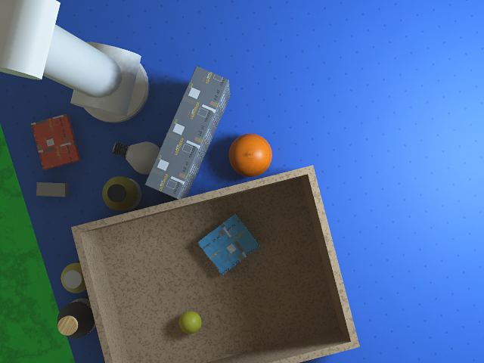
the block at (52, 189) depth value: 211 cm.
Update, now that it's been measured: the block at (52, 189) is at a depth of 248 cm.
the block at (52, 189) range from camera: 248 cm.
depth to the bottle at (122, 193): 232 cm.
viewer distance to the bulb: 246 cm.
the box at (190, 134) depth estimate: 220 cm.
